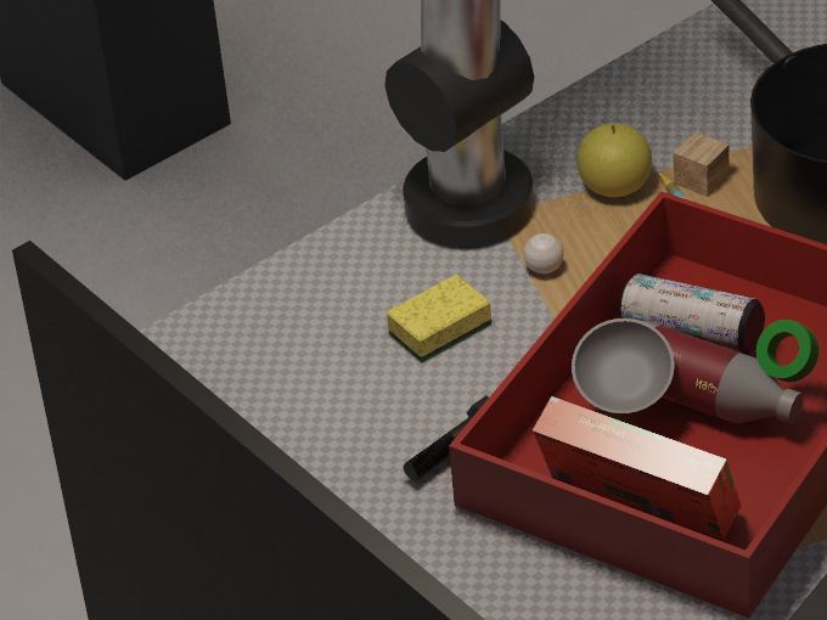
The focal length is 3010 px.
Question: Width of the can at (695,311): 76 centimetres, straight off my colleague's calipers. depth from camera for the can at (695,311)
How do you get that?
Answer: 76 centimetres can't be right, so I'll go by the picture.
Physical size: about 4.6 cm
Edges: (685, 334), (699, 287)
Size in the image = sqrt((699 - 685)^2 + (334 - 287)^2) = 49 px
Distance from the camera = focal length * physical size / size in the image = 3010 * 4.6 / 49 = 282.6 cm
